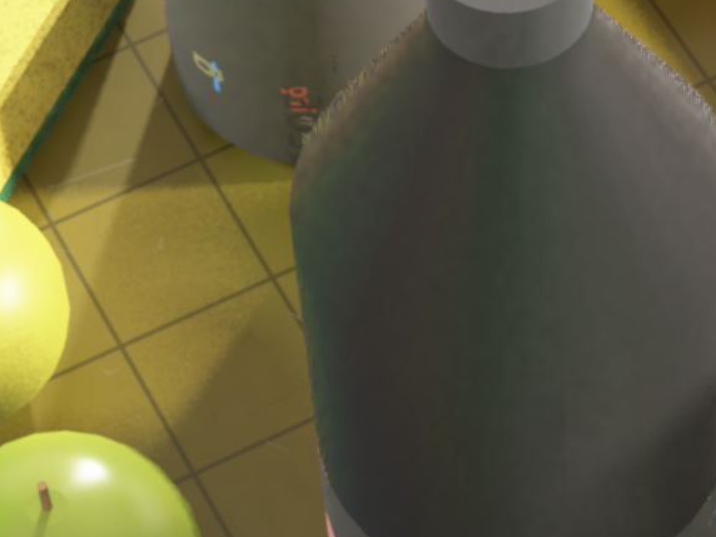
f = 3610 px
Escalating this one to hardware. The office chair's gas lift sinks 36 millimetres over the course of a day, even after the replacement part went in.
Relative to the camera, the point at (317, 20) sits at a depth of 930 millimetres.
